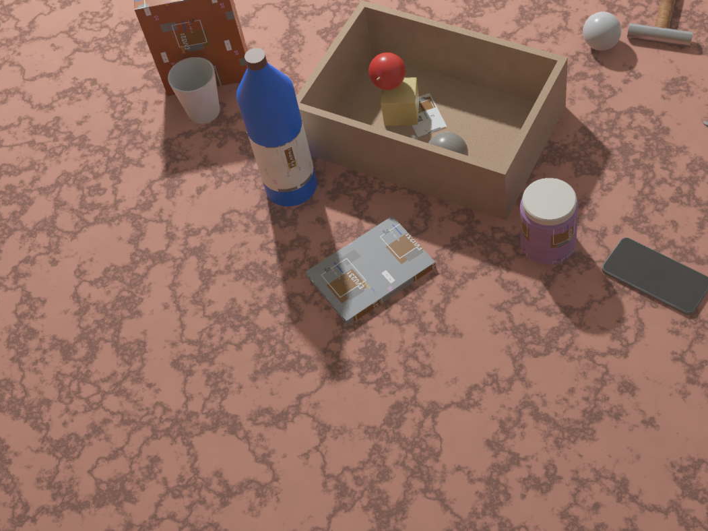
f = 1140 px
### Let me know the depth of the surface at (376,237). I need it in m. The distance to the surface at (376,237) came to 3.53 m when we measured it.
3.53 m

